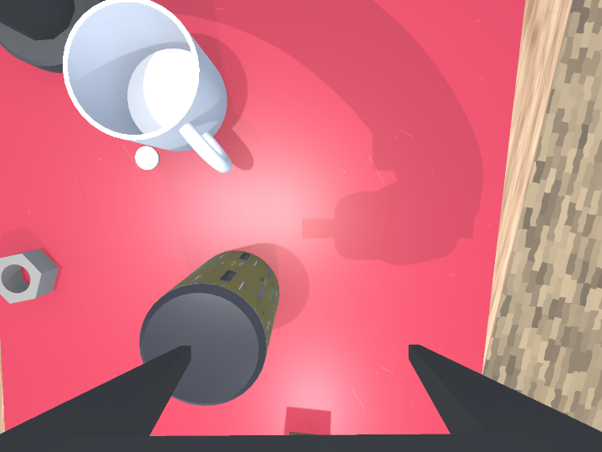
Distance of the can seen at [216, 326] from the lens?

20 centimeters

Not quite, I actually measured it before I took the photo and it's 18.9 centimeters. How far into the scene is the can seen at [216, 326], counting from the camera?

18.9 centimeters

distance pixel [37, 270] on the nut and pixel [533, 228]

113 centimeters

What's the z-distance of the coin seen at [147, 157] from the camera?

28 centimeters

